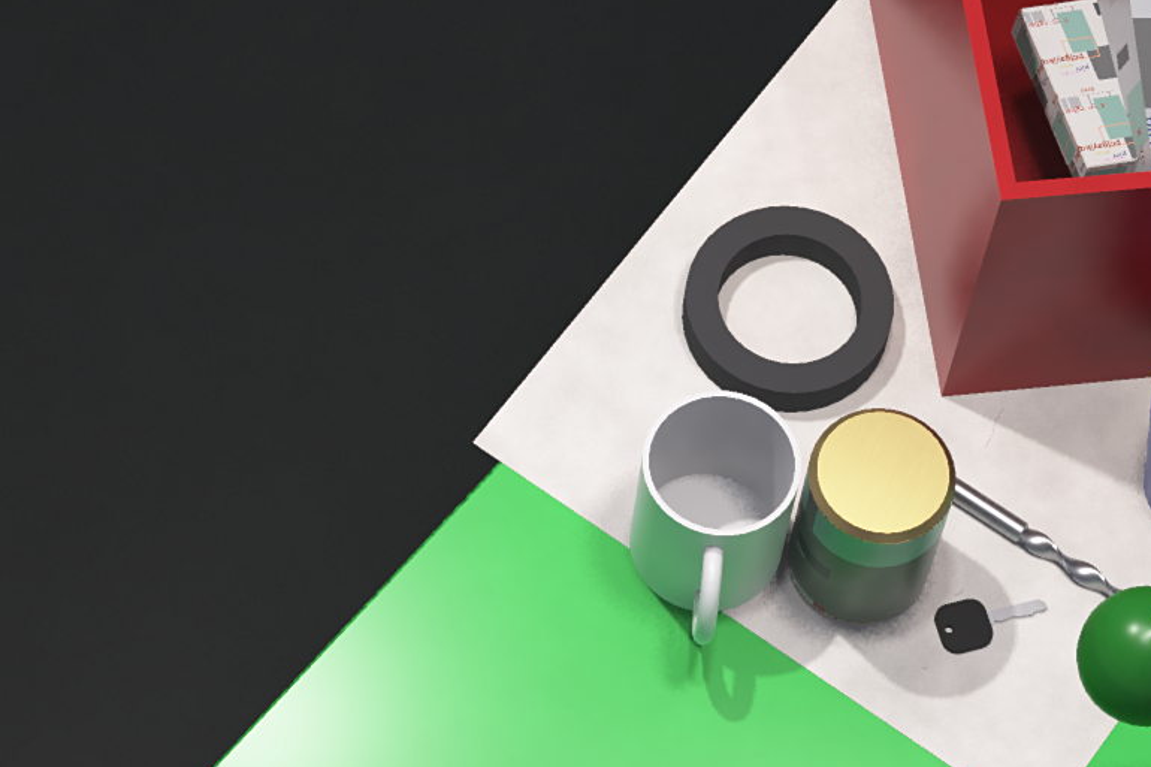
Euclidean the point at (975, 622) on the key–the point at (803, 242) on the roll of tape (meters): 0.23
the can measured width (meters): 0.07
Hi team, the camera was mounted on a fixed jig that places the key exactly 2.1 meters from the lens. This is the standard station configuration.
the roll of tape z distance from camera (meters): 2.16
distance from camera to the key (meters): 2.1
